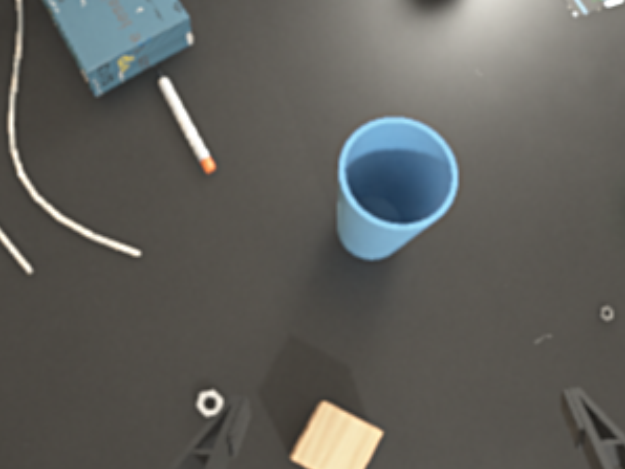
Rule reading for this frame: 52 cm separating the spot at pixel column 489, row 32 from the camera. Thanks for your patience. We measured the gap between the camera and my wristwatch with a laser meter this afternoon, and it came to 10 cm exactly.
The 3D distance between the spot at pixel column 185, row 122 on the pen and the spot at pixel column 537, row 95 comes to 25.8 cm.
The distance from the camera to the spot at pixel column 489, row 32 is 52 cm.
